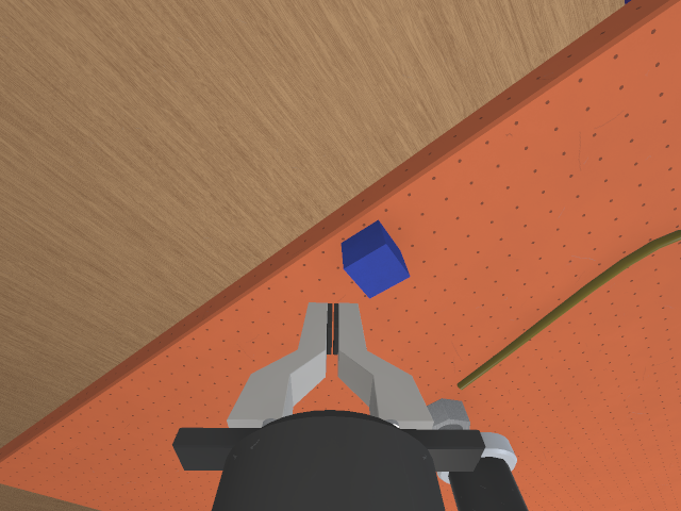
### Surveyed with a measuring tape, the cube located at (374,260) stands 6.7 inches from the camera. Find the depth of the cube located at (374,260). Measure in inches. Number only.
6.7

